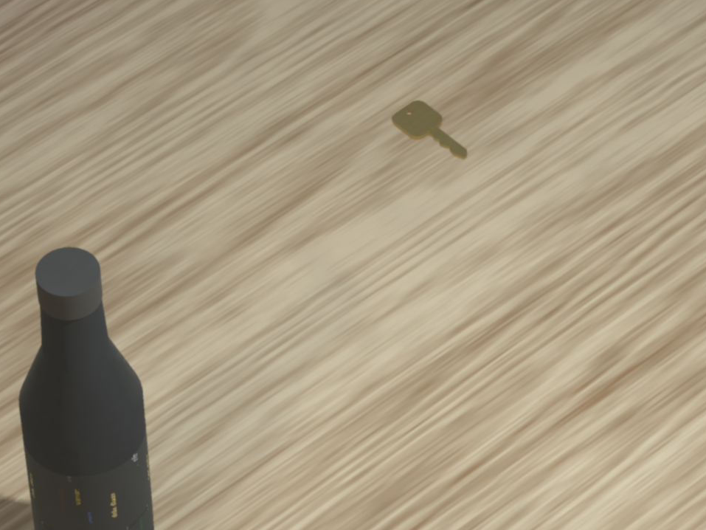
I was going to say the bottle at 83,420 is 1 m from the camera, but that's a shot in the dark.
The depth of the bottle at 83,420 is 1.5 m.
